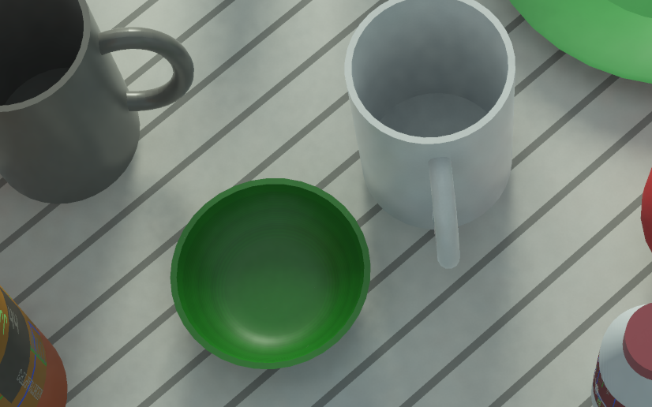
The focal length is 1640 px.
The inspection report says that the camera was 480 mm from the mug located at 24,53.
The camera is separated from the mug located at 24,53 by 480 mm.
